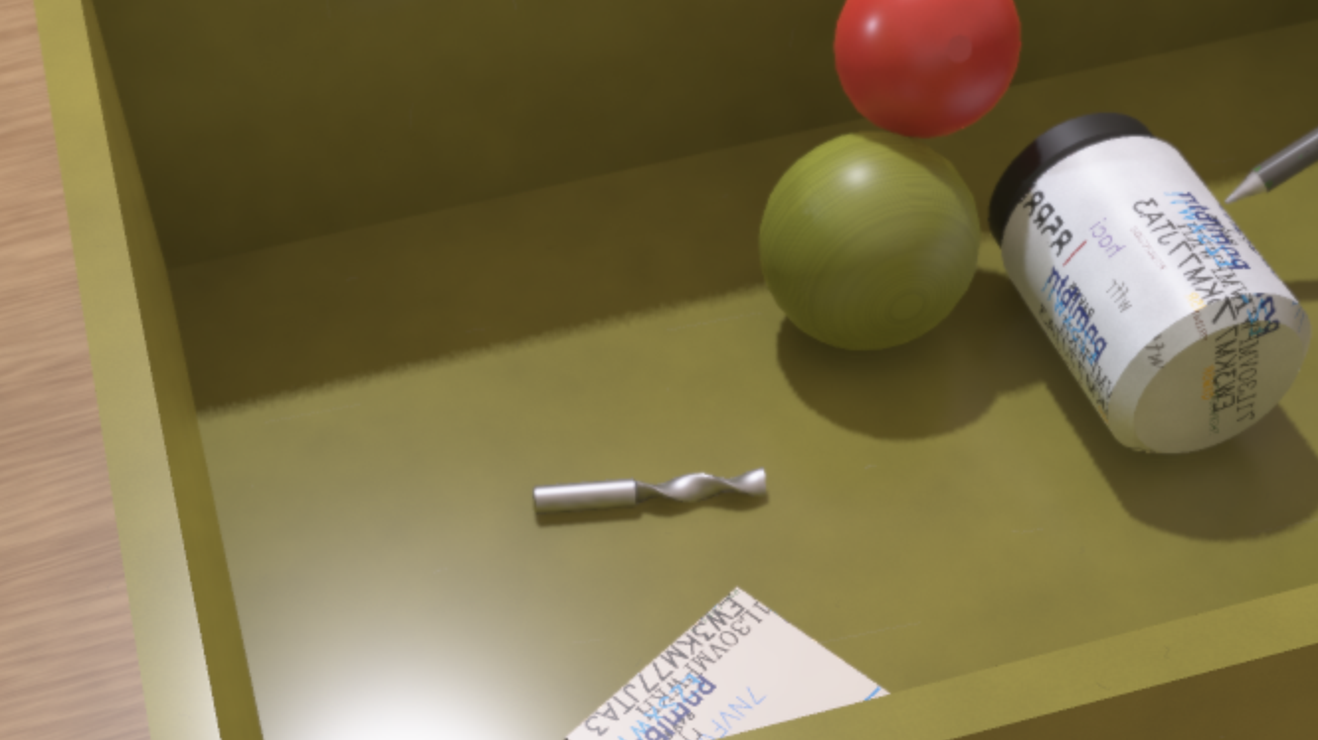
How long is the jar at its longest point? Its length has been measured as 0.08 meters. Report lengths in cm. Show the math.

Physical span: about 8.0 cm (given)
So the length is 8.0 cm.
